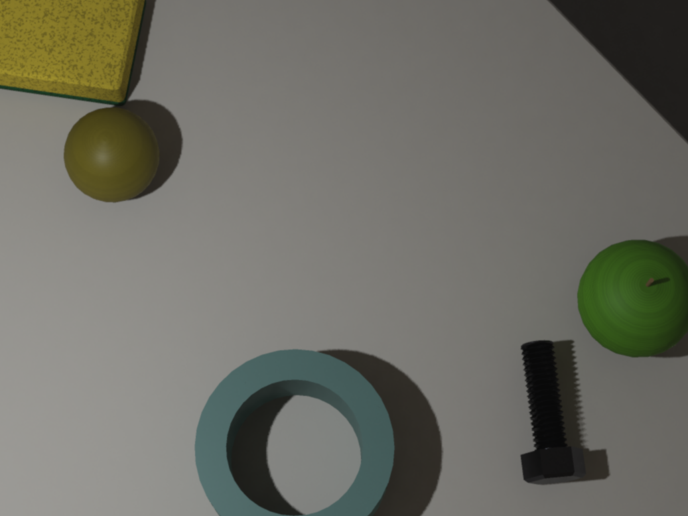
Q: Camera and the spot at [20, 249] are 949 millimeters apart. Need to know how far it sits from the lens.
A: 949 millimeters
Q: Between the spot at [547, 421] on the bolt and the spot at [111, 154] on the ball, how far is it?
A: 294 millimeters
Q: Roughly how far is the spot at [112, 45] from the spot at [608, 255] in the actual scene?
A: 323 millimeters
